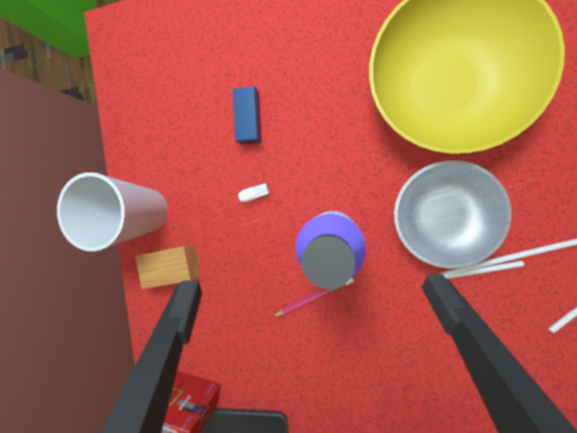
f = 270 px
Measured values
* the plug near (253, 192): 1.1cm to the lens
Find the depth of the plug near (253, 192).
Roughly 30.4cm. The 1.1cm figure must have the wrong number or unit.
